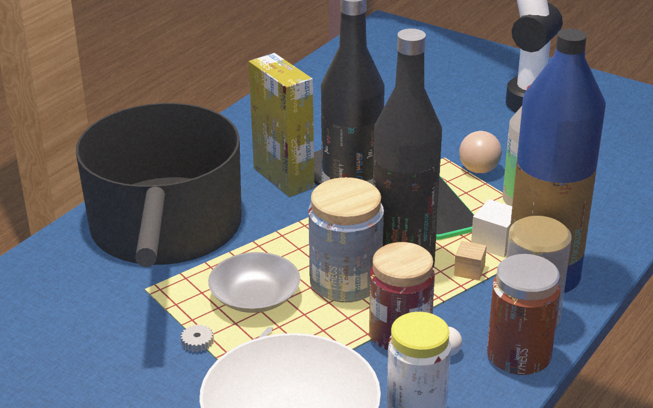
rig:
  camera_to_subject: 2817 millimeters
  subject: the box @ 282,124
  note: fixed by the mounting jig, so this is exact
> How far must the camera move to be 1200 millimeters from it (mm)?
1617 millimeters
